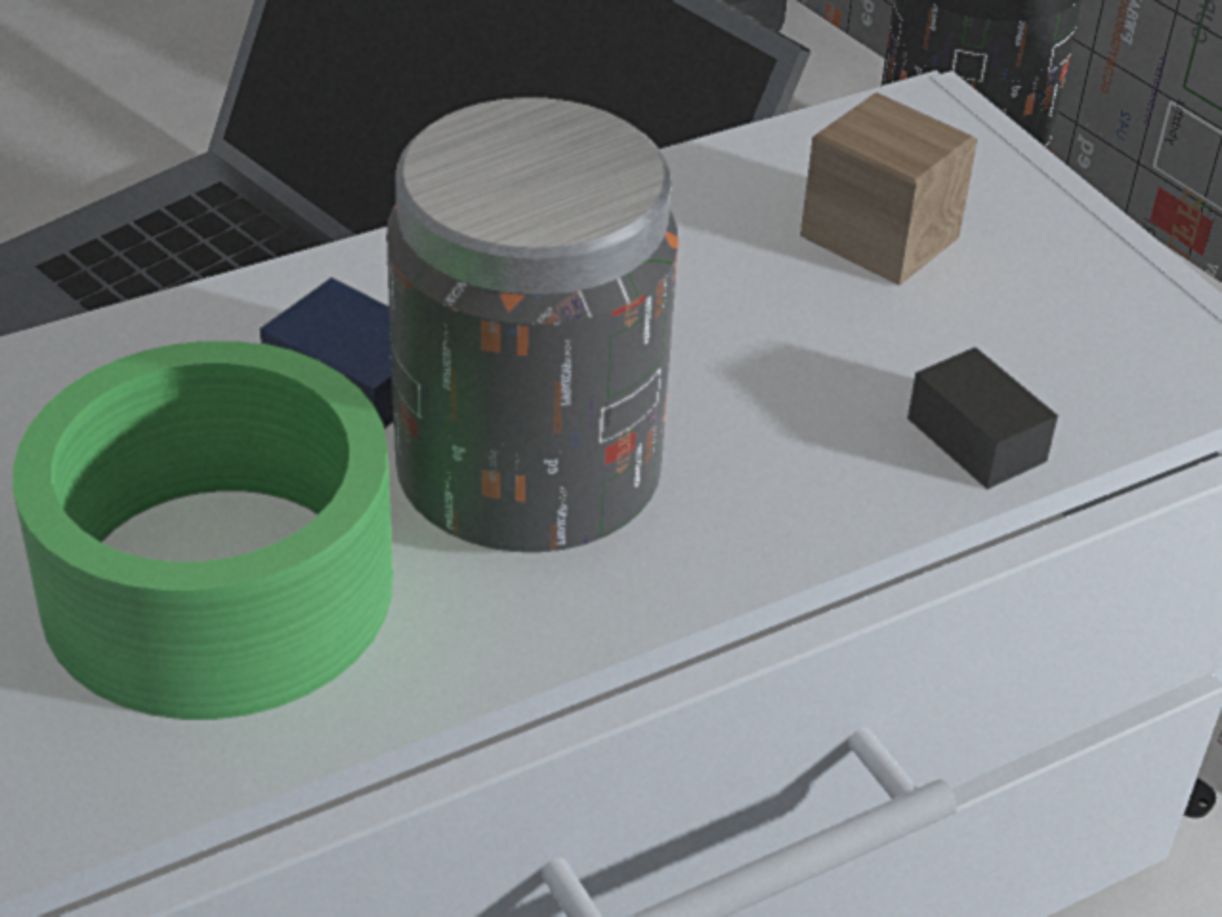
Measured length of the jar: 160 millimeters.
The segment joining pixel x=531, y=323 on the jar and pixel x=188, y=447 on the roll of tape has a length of 157 millimeters.
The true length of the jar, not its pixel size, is 160 millimeters.
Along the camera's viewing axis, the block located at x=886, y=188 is 865 millimeters out.
